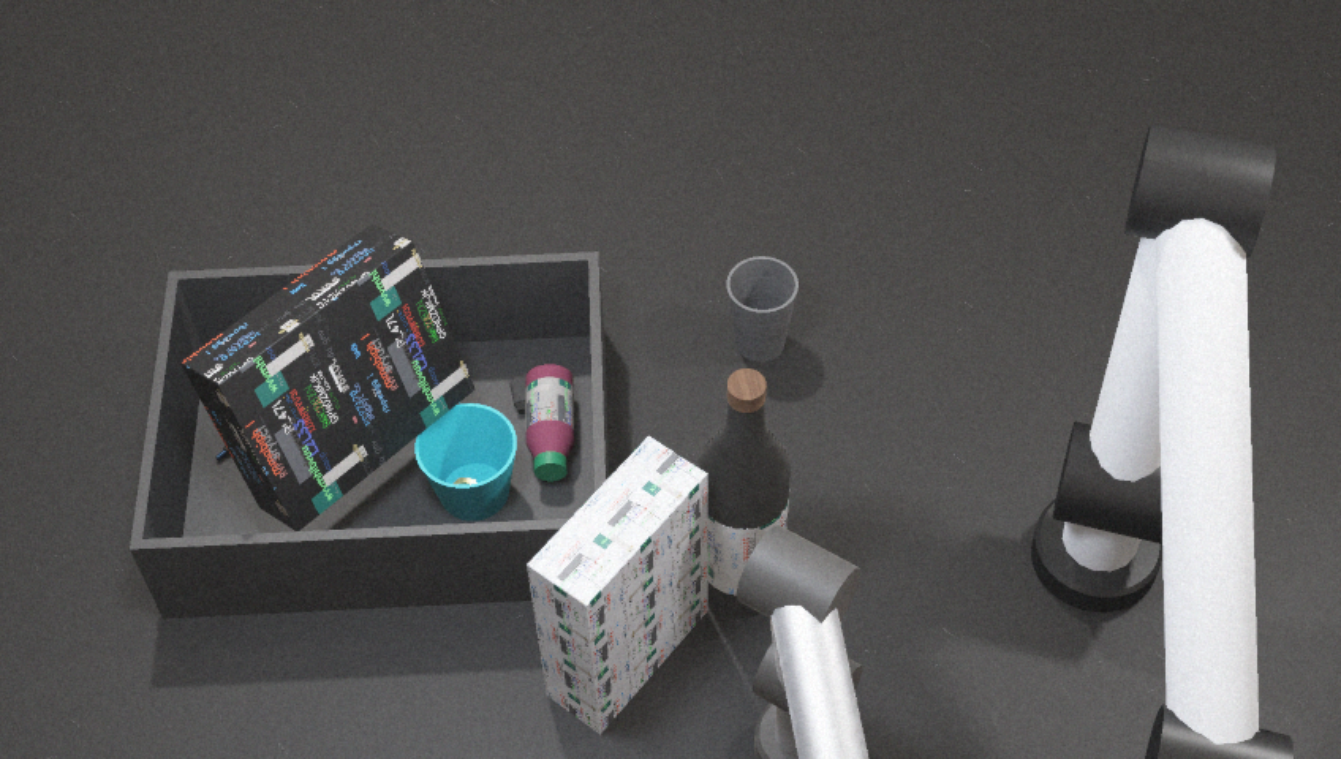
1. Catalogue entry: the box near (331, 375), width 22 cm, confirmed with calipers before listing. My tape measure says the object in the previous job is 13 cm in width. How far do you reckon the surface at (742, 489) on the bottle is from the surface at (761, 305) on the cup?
37 cm
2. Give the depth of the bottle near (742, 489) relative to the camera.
It's 151 cm away.
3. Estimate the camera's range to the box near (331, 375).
That's 160 cm.
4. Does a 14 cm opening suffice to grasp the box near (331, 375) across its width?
no
